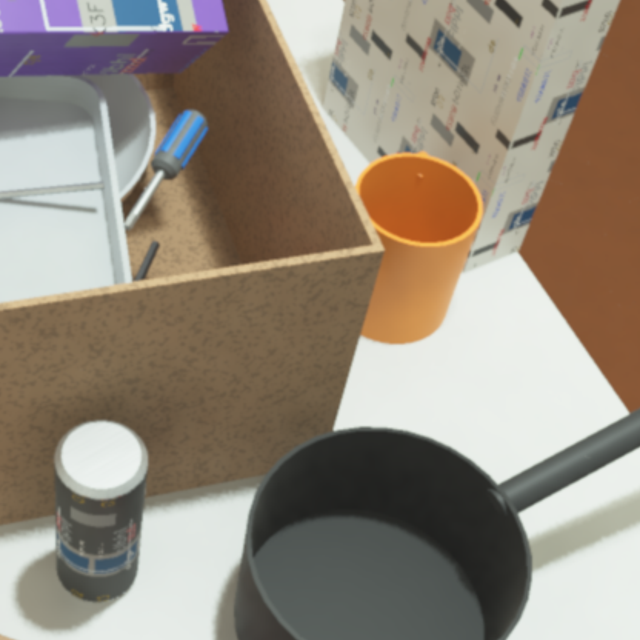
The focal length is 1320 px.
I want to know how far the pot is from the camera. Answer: about 87.1 centimetres
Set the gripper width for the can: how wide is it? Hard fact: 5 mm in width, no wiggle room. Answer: It looks closer to 5 centimetres, so I'd double-check that 5 mm.
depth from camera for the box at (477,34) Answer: about 91.8 centimetres
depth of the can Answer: about 74.6 centimetres
